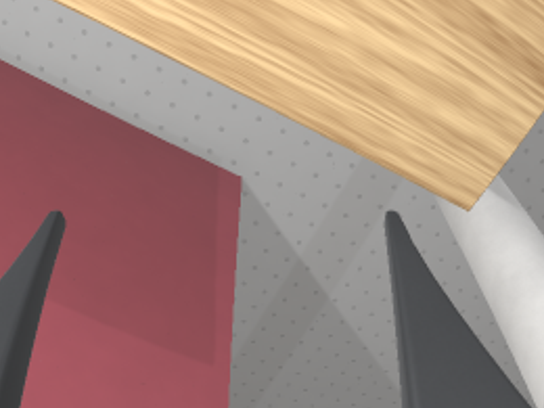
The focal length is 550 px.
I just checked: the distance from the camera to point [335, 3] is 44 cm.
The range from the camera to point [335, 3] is 44 cm.
